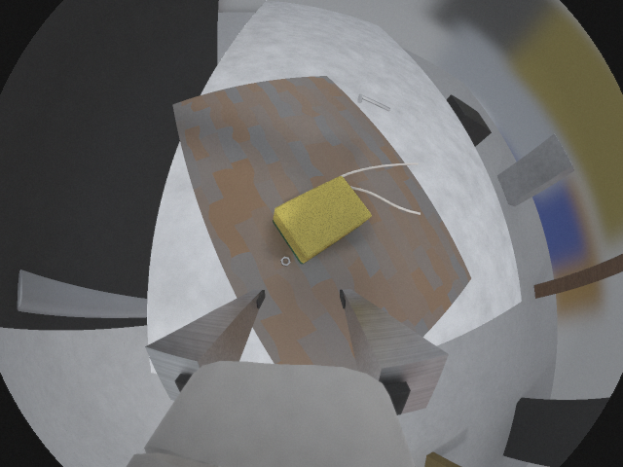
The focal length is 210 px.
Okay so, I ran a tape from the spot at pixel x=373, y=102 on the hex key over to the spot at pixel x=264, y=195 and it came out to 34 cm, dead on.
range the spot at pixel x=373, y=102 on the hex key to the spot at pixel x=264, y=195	34 cm
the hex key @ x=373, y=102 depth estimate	40 cm
